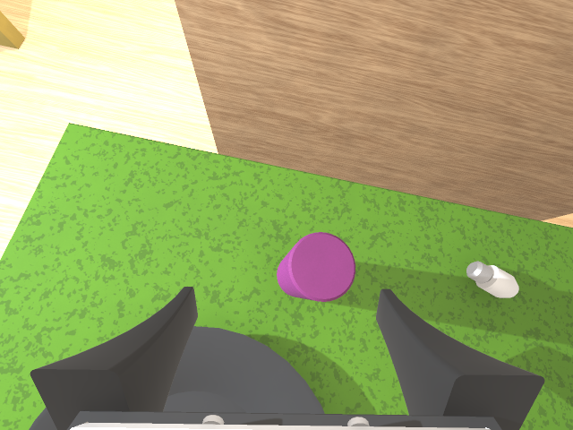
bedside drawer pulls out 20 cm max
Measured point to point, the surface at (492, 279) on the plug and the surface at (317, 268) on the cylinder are 17.4 cm apart.
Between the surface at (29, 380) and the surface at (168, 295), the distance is 9.9 cm.
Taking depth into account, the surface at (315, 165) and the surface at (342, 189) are 54.8 cm apart.
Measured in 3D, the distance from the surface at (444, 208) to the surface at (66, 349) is 32.5 cm.
